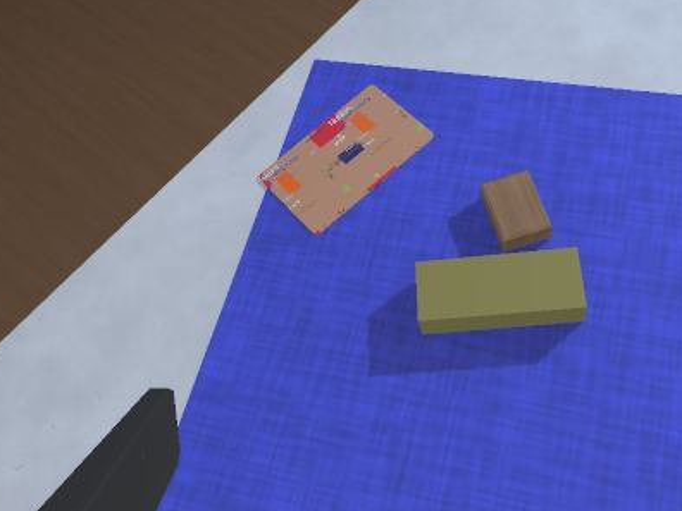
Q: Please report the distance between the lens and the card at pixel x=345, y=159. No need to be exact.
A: Depth: 41 centimeters.
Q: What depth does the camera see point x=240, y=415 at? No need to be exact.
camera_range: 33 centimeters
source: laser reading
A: 33 centimeters.
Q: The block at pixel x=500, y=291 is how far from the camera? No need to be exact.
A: The depth is 31 centimeters.
